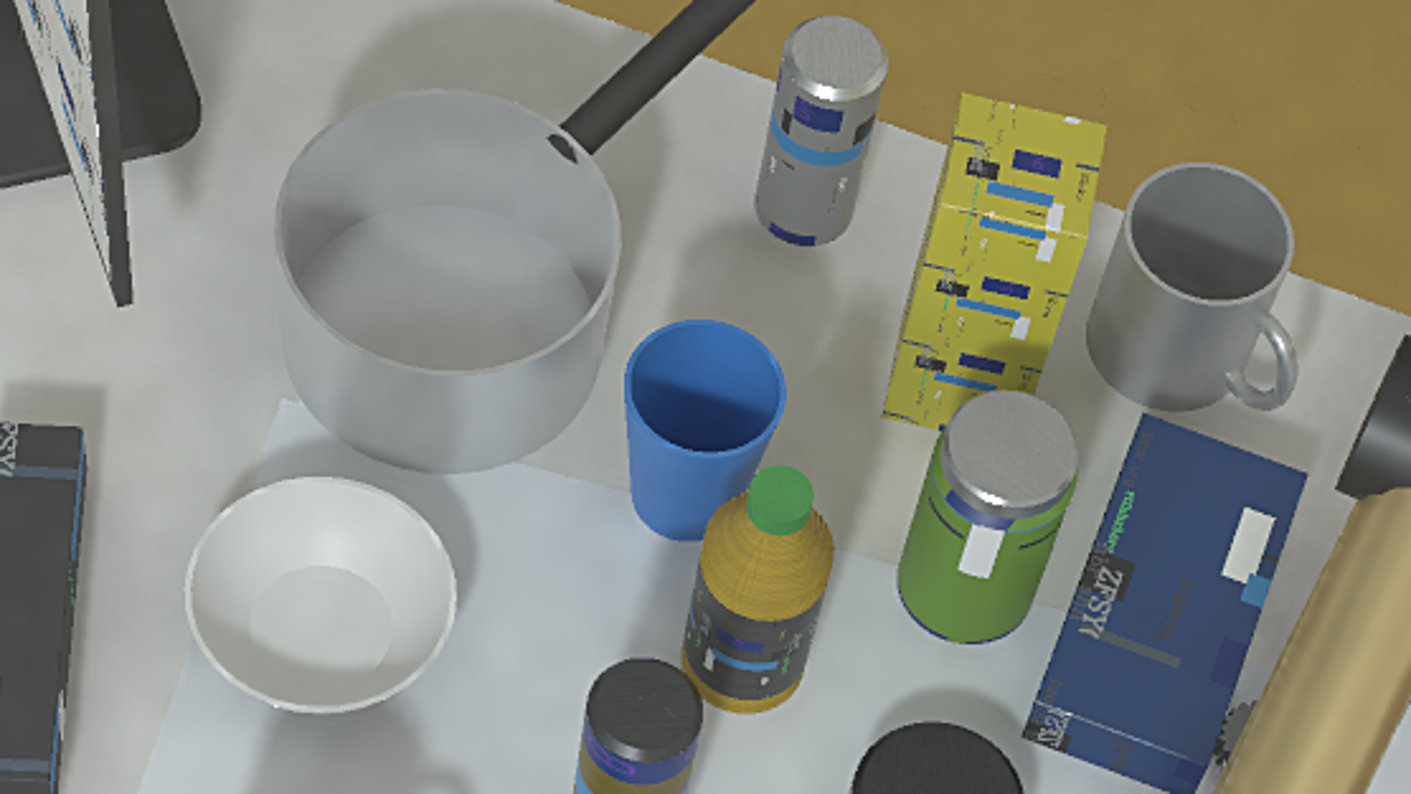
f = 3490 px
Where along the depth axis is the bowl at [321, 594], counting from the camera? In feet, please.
~5.7 feet
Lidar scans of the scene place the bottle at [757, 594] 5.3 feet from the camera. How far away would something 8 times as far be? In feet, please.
42.4 feet
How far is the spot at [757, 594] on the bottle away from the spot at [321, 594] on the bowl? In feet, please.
~0.8 feet
